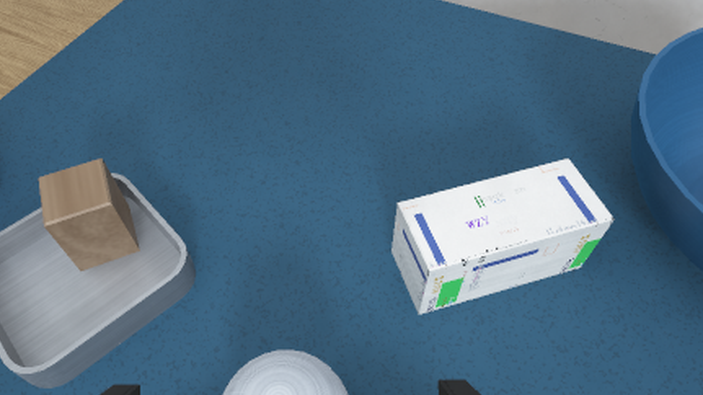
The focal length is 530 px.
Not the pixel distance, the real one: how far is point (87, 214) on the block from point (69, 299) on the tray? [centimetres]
5.5
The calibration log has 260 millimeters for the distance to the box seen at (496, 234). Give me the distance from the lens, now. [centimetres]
26
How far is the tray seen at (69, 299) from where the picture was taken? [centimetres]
28.7
